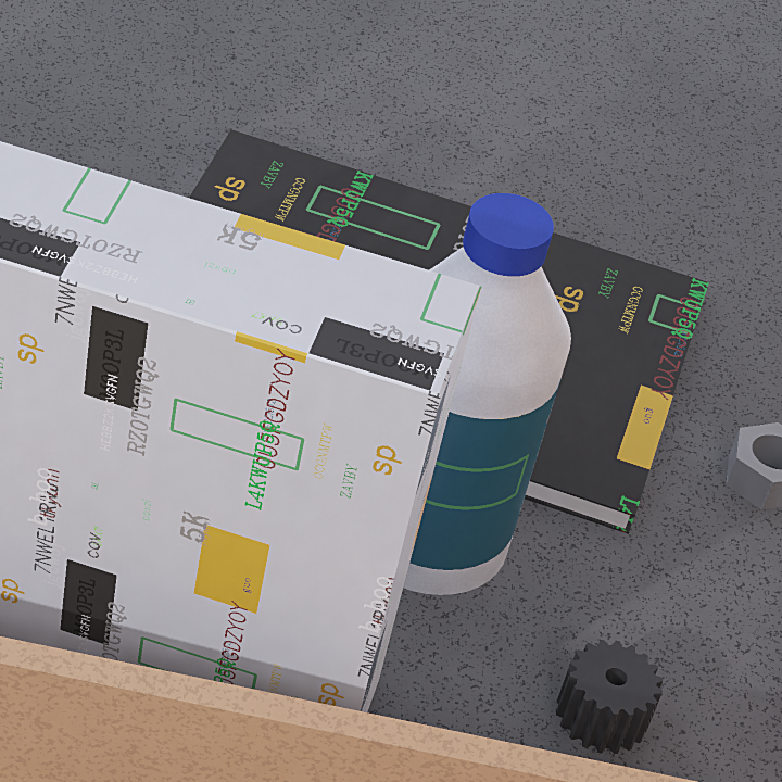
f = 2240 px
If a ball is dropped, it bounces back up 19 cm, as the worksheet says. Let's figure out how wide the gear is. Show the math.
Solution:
Distance ≈ 82.5 cm
Endpoints: (563, 680), (652, 712)
Apparent span = √((652 - 563)² + (712 - 680)²) = 95 px
True span = distance × apparent span / focal length = 82.5 × 95 / 2240 = 3.5 cm
